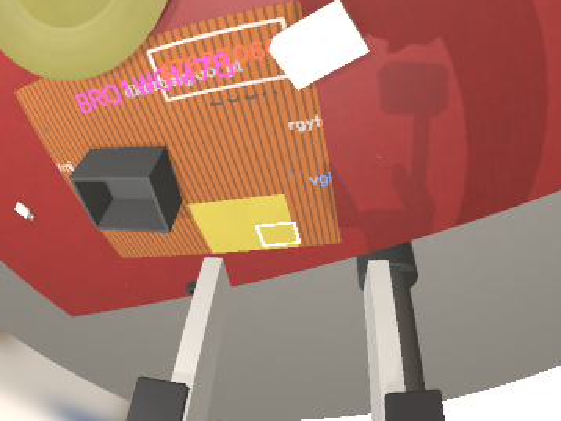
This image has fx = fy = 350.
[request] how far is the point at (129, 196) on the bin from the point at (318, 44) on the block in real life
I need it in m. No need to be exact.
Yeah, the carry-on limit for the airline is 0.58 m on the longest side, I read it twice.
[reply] ~0.31 m.
